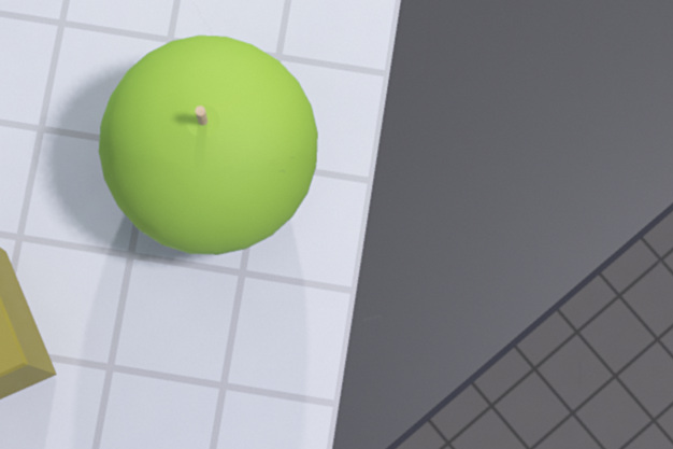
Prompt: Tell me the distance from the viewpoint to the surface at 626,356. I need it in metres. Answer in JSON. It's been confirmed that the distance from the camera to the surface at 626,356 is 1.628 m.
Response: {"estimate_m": 1.628}

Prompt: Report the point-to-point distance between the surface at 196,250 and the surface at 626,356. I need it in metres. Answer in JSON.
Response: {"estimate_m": 1.234}

